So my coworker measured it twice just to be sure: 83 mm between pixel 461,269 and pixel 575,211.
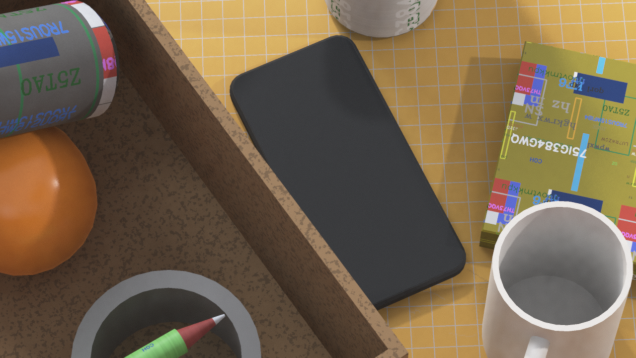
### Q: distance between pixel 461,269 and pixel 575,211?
83 mm

